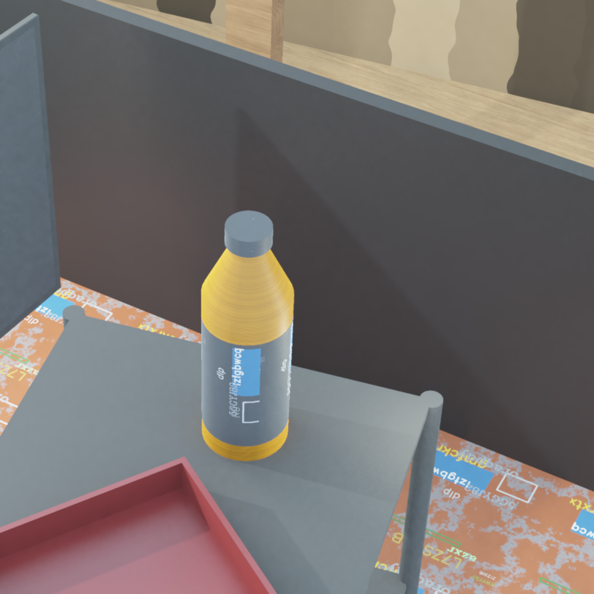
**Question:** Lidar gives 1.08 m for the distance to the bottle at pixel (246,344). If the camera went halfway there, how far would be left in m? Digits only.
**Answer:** 0.54

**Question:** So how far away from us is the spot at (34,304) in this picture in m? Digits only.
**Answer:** 1.96

